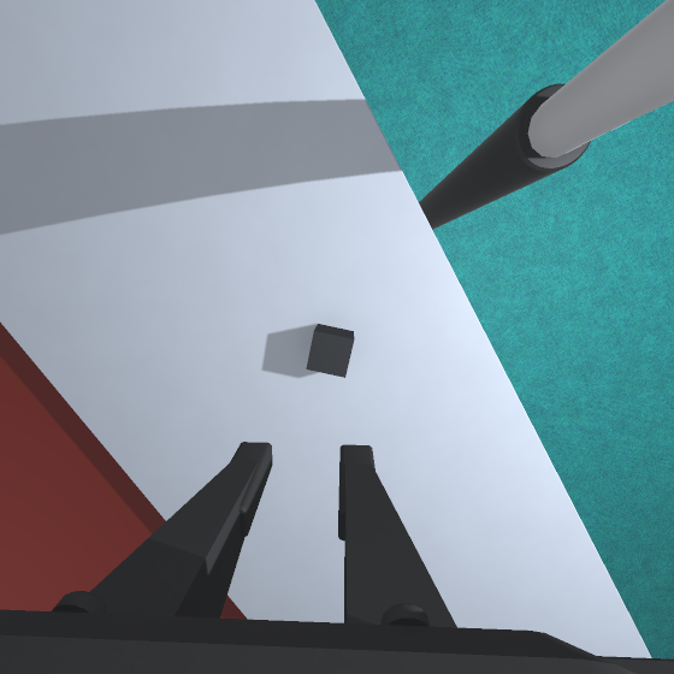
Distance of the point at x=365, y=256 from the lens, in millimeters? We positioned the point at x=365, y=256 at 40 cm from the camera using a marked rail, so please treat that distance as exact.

400

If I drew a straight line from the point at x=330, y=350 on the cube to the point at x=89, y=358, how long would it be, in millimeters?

362

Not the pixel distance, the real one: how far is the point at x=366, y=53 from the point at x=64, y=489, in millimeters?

1406

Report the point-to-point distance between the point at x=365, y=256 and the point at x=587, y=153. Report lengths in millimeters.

1178

